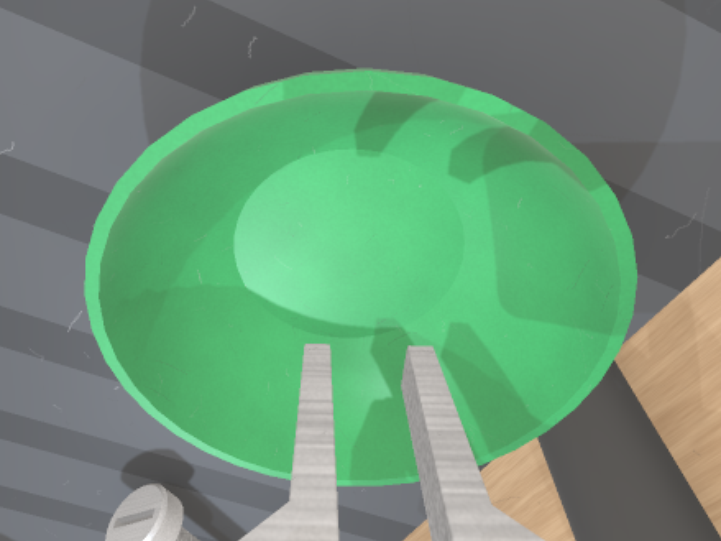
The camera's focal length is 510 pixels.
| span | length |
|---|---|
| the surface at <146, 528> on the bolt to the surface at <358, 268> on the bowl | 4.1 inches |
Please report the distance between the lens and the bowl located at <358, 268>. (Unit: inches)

~4.2 inches.

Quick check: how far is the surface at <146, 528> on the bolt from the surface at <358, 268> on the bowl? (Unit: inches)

4.1 inches.

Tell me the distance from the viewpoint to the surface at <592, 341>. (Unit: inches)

~3.6 inches.

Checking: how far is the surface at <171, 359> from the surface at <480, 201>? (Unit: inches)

~2.7 inches.

